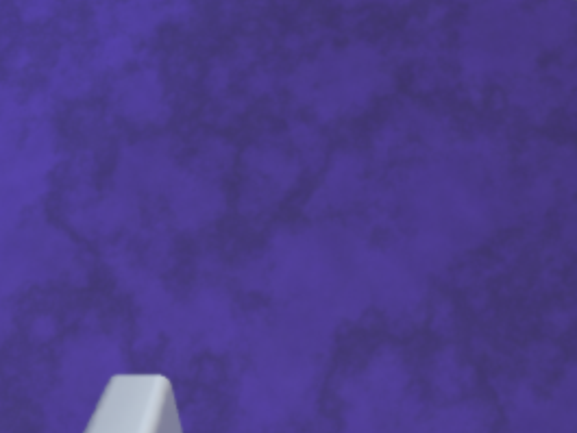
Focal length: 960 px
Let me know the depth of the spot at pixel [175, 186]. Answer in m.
1.129m

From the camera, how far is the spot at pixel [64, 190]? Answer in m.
1.153m

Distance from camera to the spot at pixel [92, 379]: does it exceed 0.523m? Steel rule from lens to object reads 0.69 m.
yes

